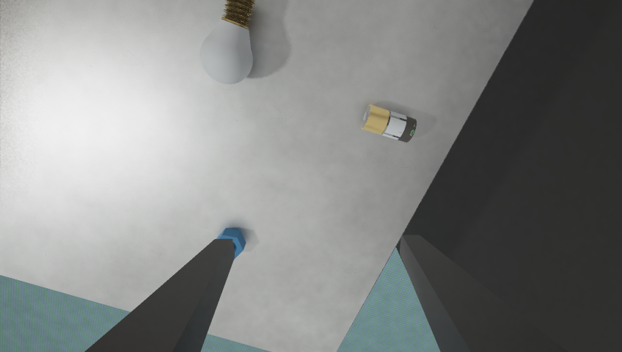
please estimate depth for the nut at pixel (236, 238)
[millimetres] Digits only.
353
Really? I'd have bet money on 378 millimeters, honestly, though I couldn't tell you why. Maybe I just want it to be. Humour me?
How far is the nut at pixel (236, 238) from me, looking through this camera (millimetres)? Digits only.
353
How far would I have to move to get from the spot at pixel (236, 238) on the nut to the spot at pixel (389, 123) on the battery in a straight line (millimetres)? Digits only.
218
